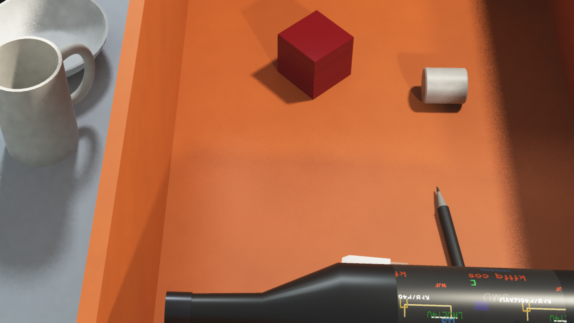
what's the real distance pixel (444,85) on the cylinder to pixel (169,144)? About 10.3 in
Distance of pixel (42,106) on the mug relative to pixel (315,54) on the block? About 10 in
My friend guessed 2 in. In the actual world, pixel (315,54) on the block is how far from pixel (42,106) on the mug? About 10 in
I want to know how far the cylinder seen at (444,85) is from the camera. About 37.5 in
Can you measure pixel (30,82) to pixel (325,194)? About 11.4 in
